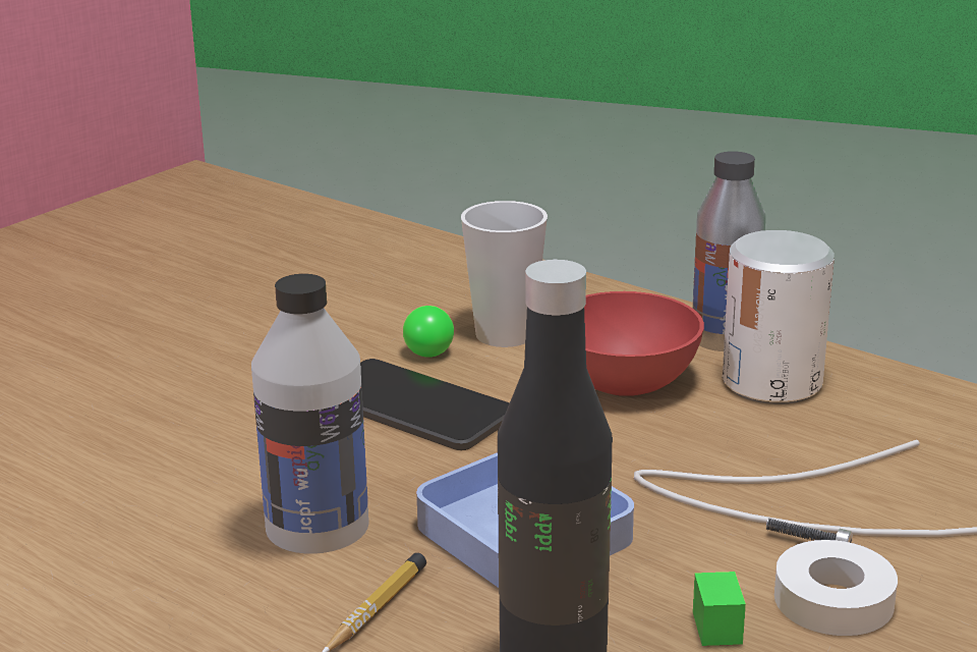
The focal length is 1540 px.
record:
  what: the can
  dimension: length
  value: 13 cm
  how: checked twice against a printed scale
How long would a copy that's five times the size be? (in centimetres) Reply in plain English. That comes to 65 cm.
